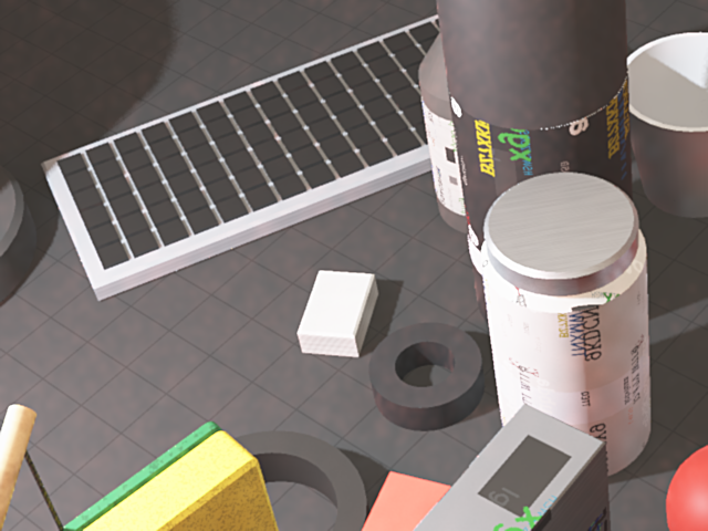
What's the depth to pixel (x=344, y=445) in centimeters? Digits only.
82
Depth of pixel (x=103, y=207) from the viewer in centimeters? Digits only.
96
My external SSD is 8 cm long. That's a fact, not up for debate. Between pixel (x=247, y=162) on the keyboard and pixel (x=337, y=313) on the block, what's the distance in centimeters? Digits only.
15
